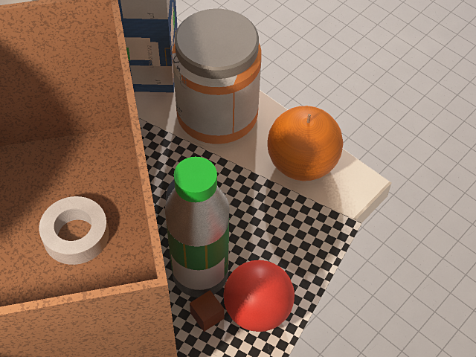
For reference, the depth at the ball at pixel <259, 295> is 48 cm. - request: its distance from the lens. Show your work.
Depth ≈ 48.0 cm (your figure)
Answer: 48.0 cm
